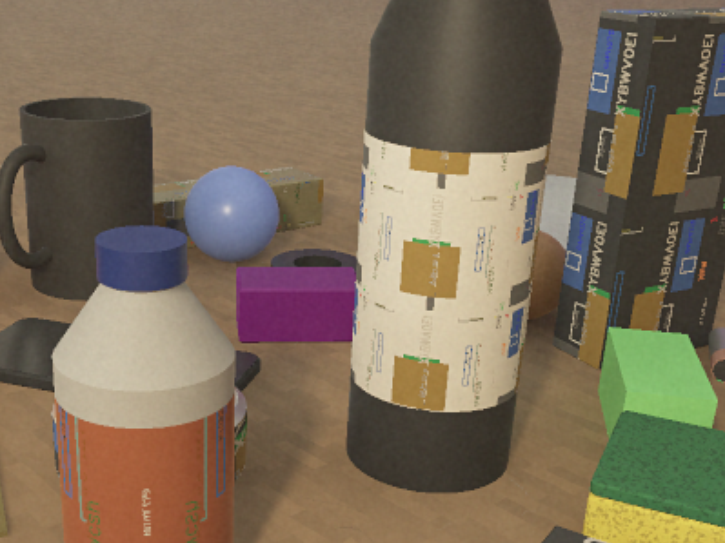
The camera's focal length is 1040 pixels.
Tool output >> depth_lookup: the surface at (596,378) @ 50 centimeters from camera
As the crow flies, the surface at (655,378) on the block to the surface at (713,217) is 12.6 centimeters.
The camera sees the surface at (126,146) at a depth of 54.4 centimeters.
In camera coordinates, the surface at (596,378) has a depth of 50 centimeters.
